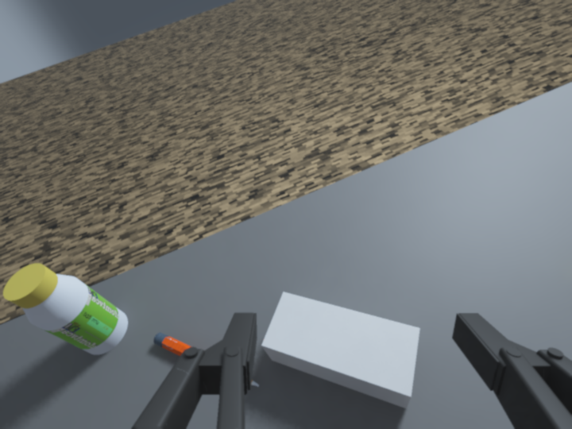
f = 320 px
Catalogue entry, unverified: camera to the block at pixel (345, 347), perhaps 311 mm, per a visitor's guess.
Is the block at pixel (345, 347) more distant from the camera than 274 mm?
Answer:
no
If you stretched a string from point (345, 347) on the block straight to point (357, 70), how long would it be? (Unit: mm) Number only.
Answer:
2350
